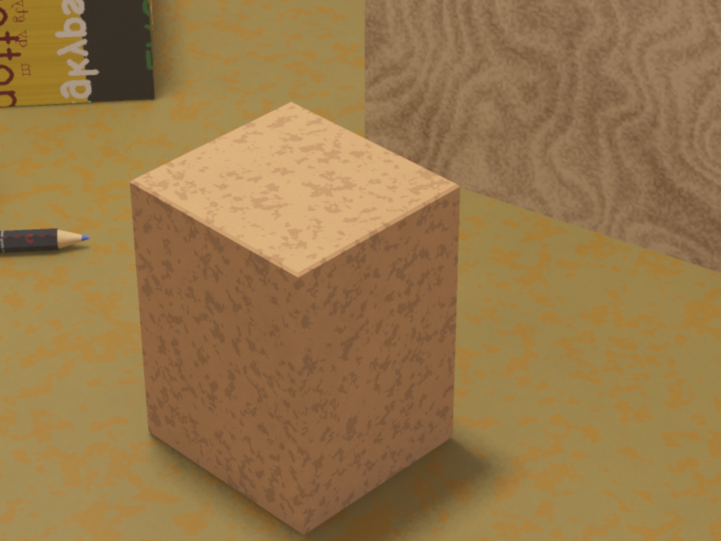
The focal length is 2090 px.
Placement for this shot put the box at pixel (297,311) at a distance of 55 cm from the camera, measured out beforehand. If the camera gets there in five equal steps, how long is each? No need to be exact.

11 cm

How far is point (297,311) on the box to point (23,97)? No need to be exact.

28 cm

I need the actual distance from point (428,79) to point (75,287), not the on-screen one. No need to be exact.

14 cm

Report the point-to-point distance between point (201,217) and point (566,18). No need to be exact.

18 cm

